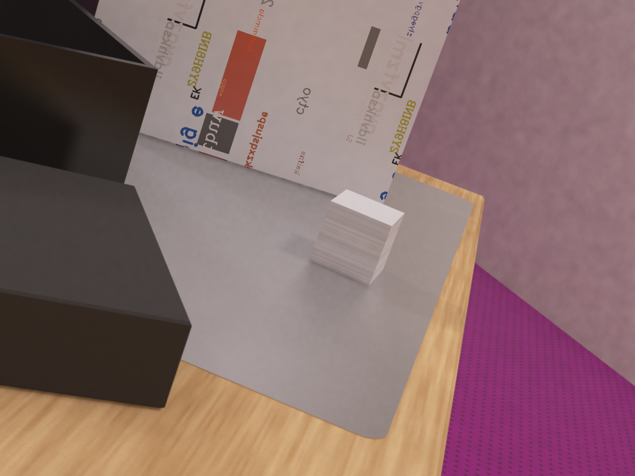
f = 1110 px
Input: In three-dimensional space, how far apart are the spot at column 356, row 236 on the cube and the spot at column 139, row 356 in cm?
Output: 18.4 centimeters
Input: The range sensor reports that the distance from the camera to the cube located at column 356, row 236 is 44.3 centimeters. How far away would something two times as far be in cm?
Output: 88.6 centimeters
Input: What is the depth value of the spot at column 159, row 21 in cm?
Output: 52.3 centimeters
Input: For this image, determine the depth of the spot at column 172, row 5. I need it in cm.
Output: 52.1 centimeters
